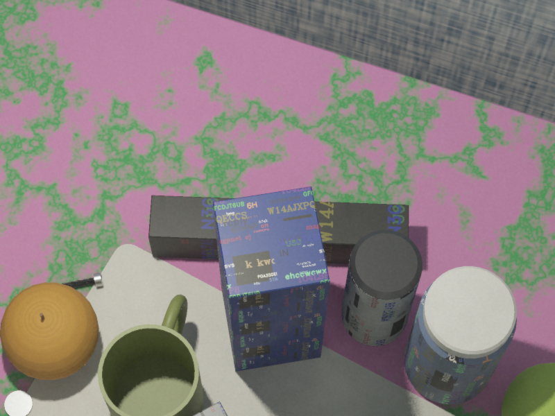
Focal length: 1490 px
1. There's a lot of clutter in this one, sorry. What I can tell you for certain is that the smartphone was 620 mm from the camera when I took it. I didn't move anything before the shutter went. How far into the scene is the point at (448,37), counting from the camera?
1422 mm.
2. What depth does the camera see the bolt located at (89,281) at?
1199 mm.
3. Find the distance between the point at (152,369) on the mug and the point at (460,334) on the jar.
267 mm.
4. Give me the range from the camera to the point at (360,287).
1070 mm.
